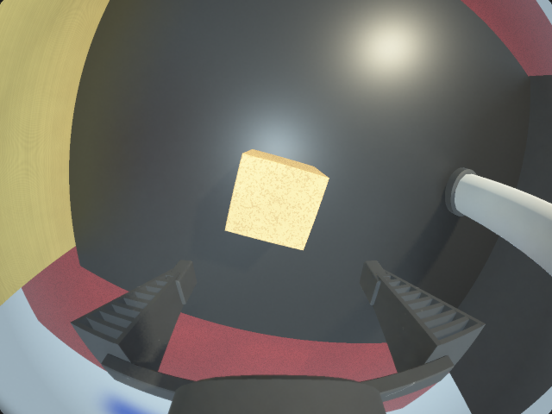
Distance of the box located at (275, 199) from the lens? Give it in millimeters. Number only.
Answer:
210
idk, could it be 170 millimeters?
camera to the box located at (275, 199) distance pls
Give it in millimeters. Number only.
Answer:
210
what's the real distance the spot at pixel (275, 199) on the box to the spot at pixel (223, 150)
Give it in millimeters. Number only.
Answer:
123
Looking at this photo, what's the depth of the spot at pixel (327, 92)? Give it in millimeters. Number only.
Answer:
255
